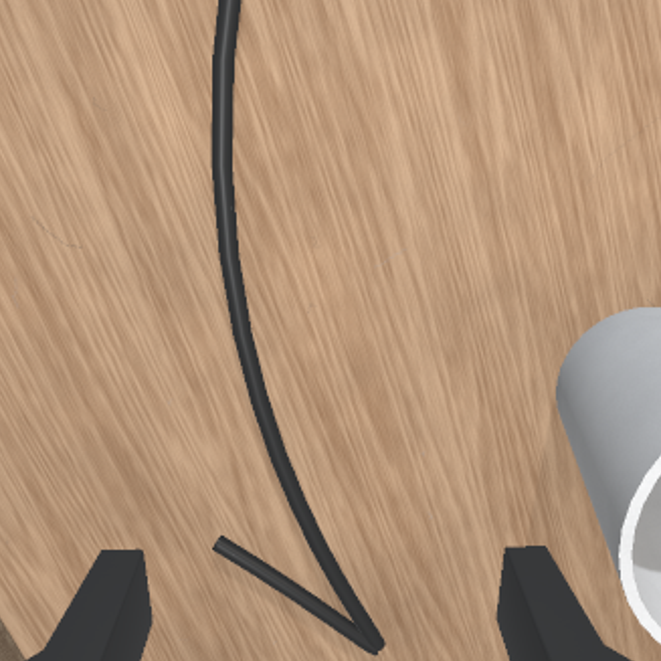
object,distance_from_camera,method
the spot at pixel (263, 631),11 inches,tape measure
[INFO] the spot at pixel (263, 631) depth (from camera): 11 inches
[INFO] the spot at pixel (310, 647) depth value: 11 inches
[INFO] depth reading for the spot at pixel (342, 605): 11 inches
